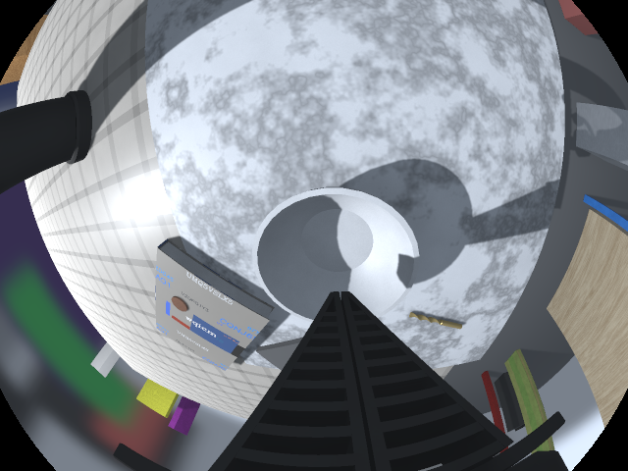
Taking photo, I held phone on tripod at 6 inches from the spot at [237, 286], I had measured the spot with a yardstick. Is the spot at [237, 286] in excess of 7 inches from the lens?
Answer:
no
